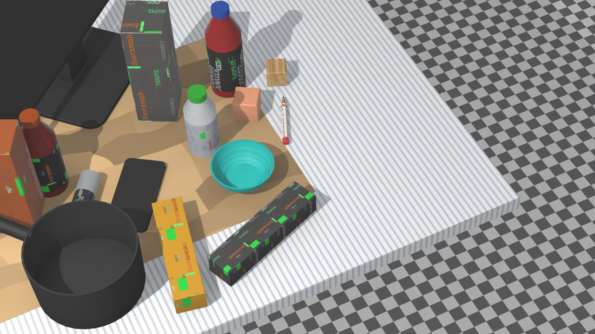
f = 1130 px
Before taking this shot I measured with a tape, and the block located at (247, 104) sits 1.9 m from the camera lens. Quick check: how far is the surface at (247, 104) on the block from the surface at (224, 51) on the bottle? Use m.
0.1

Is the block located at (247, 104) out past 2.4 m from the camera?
No.

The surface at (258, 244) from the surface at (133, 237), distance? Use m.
0.2

